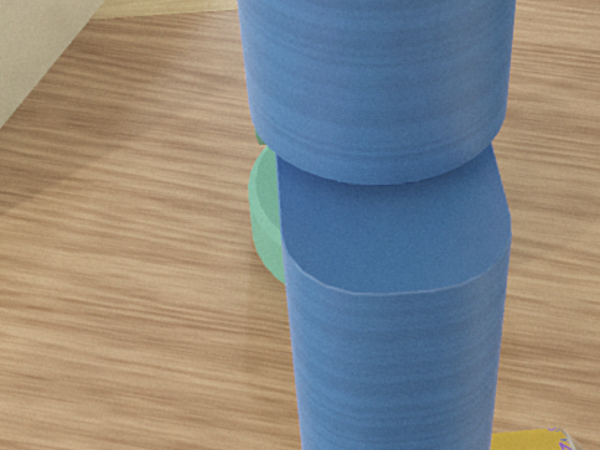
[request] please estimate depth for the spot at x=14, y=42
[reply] The camera is separated from the spot at x=14, y=42 by 67.8 cm.
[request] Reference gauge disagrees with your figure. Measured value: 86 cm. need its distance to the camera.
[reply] The spot at x=14, y=42 has a depth from the camera of 86 cm.
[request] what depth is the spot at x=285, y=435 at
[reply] Seen from the camera, the spot at x=285, y=435 lies at a depth of 66.7 cm.
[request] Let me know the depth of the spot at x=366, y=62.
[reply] The camera sees the spot at x=366, y=62 at a depth of 21.1 cm.
